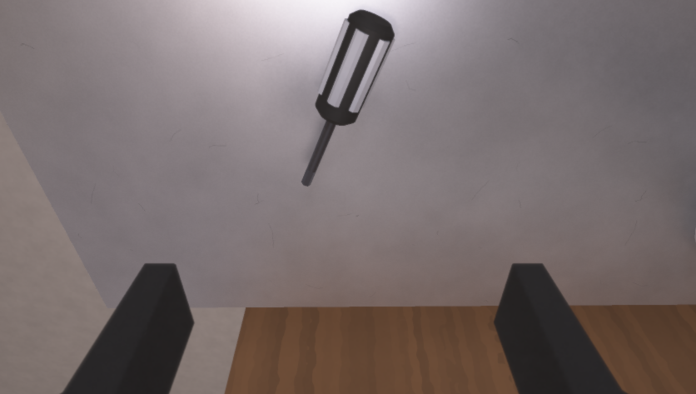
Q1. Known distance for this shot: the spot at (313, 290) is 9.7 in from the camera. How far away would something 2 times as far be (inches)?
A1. 19.4 in

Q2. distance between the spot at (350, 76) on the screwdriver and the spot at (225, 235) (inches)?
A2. 4.5 in

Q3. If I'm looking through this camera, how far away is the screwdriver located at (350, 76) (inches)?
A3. 6 in

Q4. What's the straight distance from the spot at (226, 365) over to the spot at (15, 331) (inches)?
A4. 30.4 in

